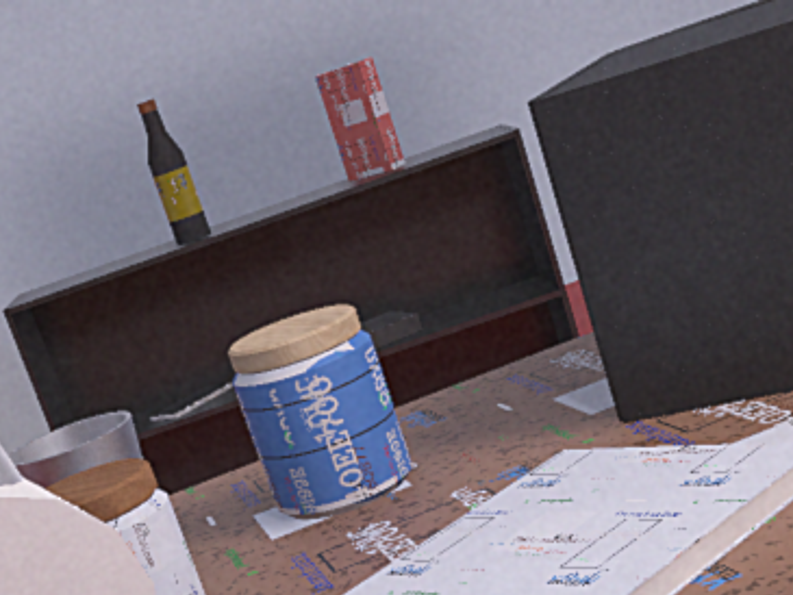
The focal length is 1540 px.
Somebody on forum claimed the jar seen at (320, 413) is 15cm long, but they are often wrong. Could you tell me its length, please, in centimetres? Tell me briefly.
Maybe 12cm.
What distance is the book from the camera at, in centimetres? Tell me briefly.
Looks like 68cm.
